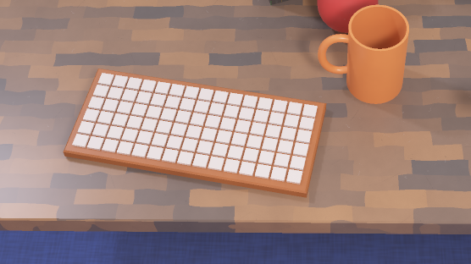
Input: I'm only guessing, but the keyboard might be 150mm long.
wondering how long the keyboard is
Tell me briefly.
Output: The true length of the keyboard, not its pixel size, is 300mm.
